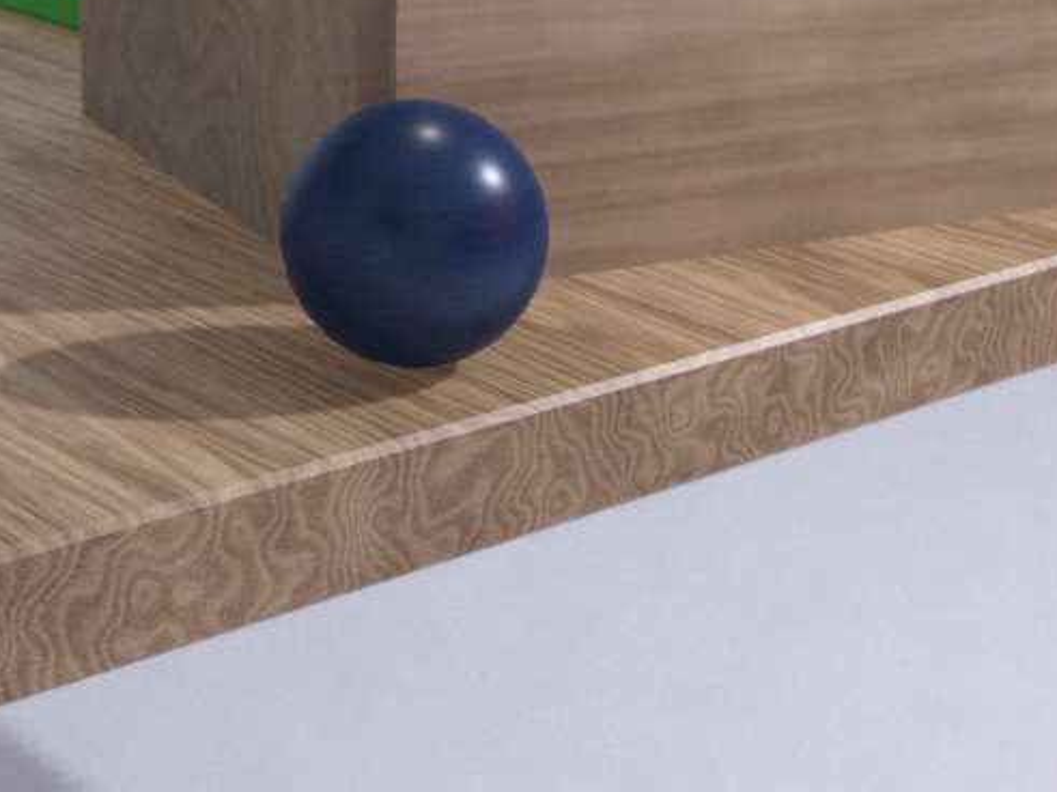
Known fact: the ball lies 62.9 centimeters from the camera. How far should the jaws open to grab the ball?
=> Roughly 7.2 centimeters
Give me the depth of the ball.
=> 62.9 centimeters
